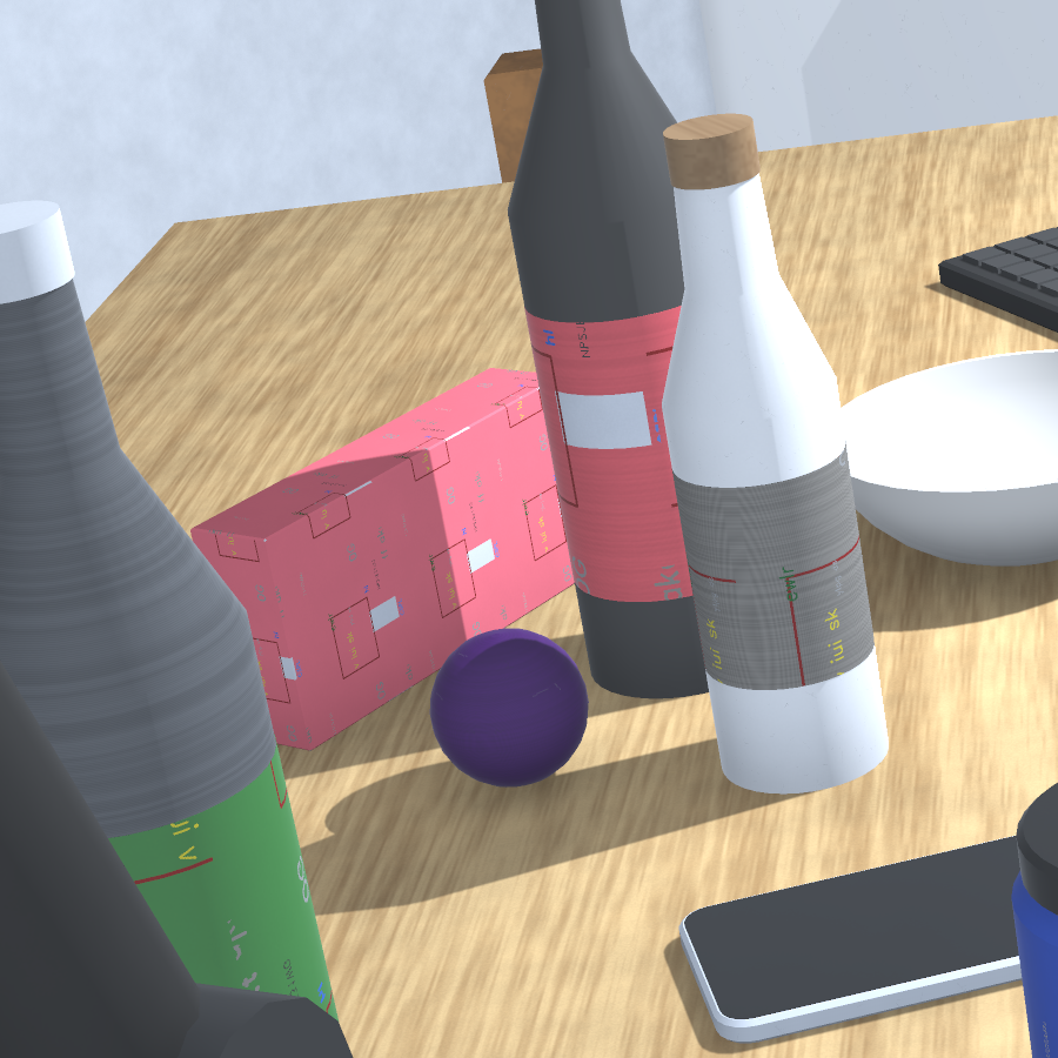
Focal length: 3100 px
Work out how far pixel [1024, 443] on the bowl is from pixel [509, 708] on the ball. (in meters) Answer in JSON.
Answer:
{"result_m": 0.321}
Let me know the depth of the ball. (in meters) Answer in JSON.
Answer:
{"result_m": 1.08}
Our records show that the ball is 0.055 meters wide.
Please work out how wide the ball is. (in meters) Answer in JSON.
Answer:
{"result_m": 0.055}
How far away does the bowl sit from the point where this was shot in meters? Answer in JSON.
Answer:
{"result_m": 1.302}
